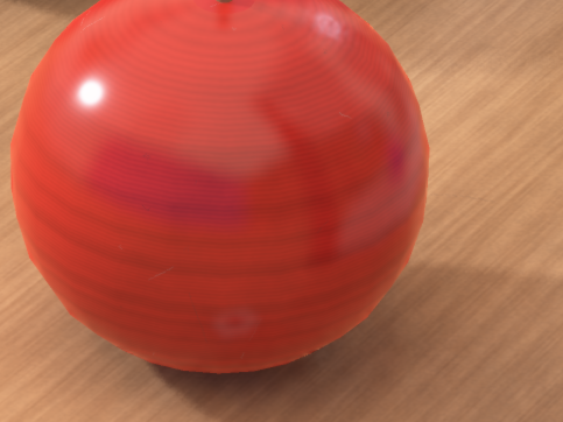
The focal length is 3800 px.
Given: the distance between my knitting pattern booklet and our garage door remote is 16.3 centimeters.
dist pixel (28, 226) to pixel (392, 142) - 5.5 centimeters
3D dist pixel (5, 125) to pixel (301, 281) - 10.4 centimeters
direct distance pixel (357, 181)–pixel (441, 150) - 8.8 centimeters
